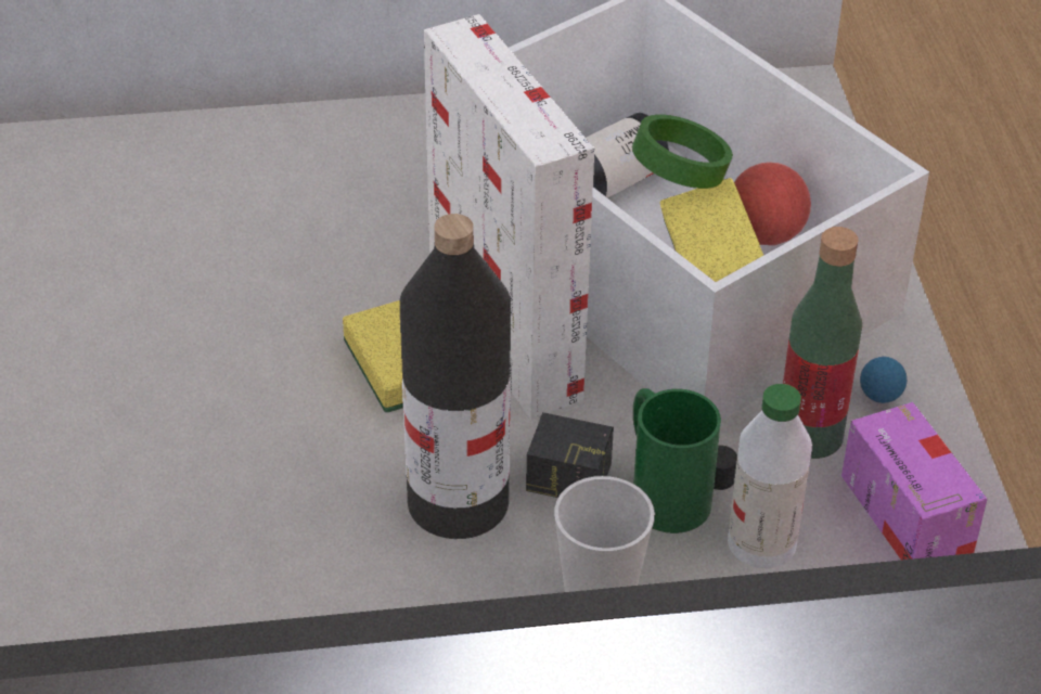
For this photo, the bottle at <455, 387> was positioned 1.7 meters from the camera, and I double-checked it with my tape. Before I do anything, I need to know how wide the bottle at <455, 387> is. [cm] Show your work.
Distance from the camera ≈ 170.0 cm (your figure)
Edges: (402, 376), (510, 376)
Span in pixels = 510 − 402 = 108 px
Focal length ≈ 2080 px
Actual span = distance from the camera × span in pixels ÷ focal length = 170.0 × 108 ÷ 2080 = 8.8 cm
